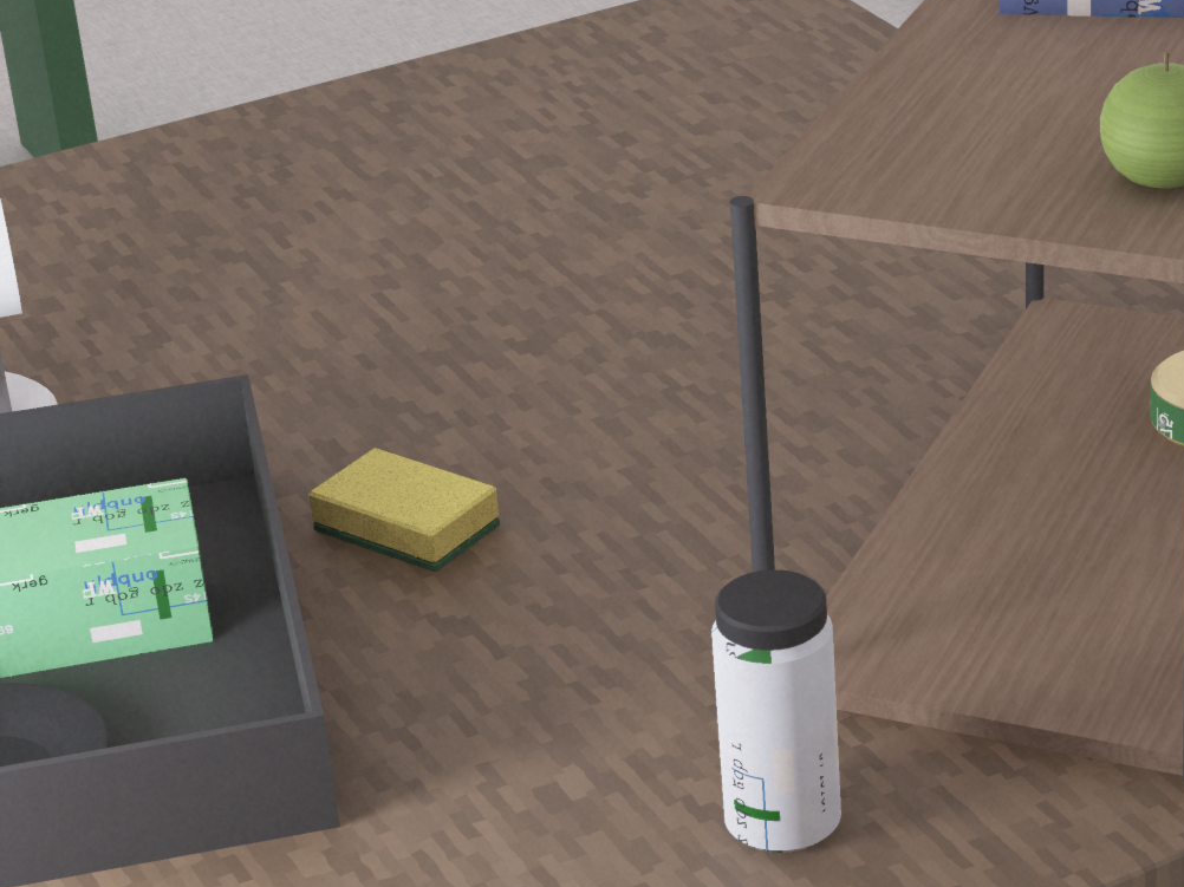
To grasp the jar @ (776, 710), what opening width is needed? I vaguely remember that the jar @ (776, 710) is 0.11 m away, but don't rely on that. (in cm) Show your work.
Depth: about 168.2 cm
Opposite edges: (717, 715), (836, 707)
Size in pixels = sqrt((836 - 717)^2 + (715 - 707)^2) = 119 px
Focal length: about 3190 px
Physical size = depth * size in pixels / focal length = 168.2 * 119 / 3190 = 6.3 cm
